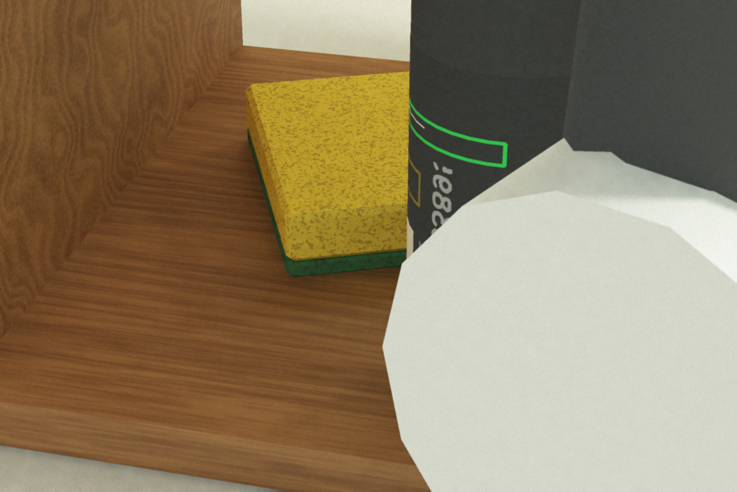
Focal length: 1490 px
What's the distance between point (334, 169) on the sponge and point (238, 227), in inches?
About 1.7 inches.
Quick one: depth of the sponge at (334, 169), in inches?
About 20.9 inches.
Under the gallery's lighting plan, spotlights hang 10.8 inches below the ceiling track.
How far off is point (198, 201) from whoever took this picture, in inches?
About 22.1 inches.
